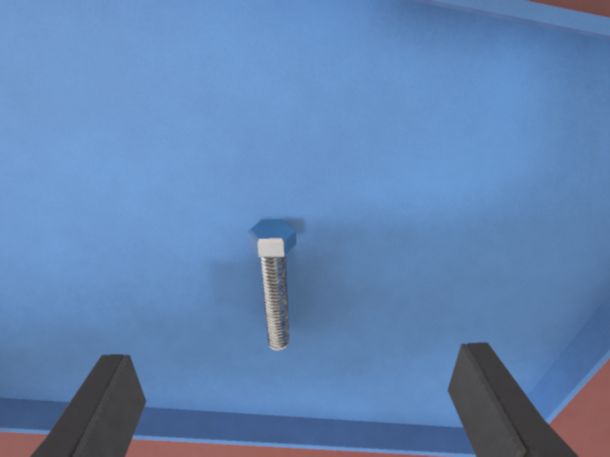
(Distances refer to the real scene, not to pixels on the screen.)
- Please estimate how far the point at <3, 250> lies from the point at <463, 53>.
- 7.2 in
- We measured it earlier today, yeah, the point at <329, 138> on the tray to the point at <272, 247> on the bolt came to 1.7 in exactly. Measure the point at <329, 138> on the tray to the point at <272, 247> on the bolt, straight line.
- 1.7 in
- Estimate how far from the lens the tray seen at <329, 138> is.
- 4.8 in
